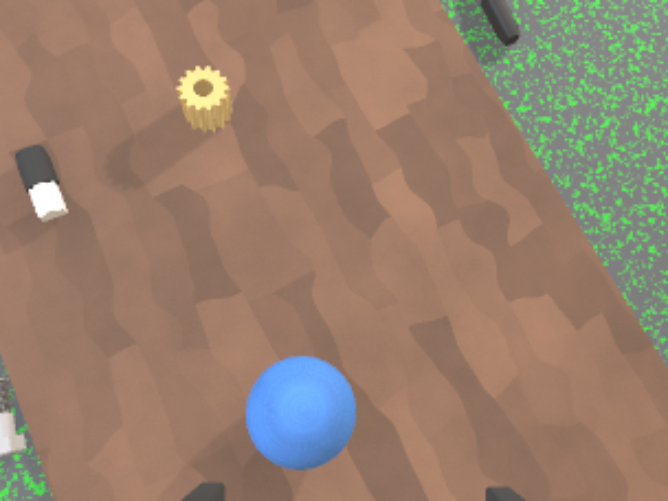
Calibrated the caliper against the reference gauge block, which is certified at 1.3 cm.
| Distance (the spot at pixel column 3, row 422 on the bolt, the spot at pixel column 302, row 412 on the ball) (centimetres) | 12.8 |
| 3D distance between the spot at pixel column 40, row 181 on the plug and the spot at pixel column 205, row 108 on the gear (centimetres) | 8.3 |
